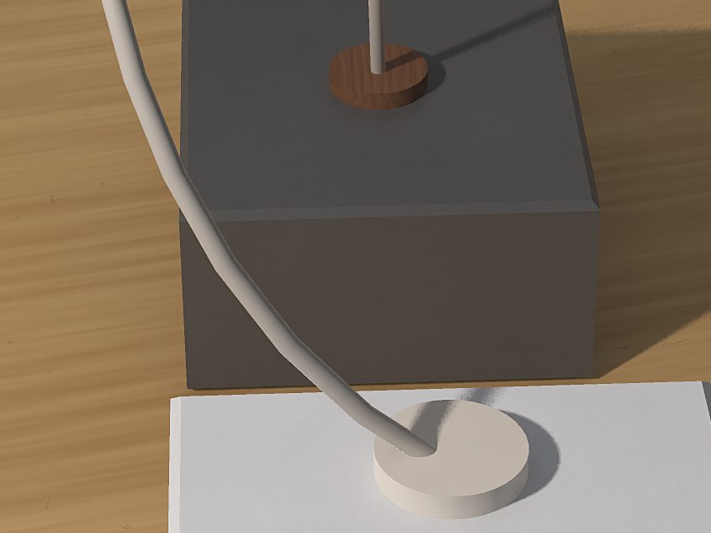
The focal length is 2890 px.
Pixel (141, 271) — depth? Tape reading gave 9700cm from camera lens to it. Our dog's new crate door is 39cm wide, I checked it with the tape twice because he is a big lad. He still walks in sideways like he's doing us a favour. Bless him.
Roughly 78cm. The 9700cm figure must have the wrong number or unit.
